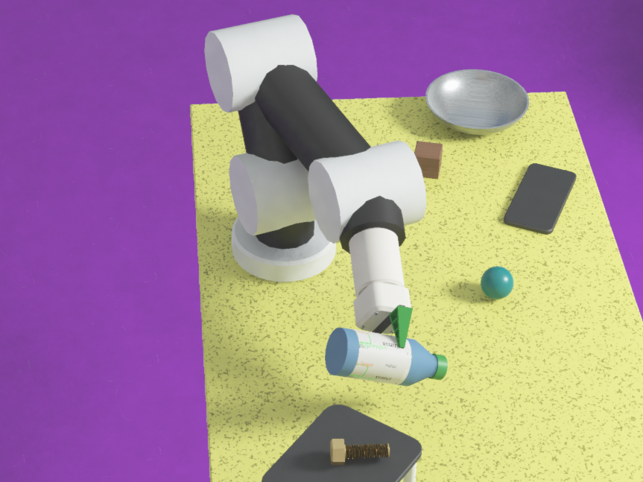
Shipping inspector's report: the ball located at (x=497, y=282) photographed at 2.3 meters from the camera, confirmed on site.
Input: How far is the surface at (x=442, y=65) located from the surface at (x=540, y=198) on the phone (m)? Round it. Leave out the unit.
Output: 1.8
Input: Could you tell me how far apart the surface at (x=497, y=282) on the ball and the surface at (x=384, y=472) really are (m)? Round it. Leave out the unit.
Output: 0.5
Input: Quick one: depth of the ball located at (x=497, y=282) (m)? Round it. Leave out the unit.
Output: 2.3
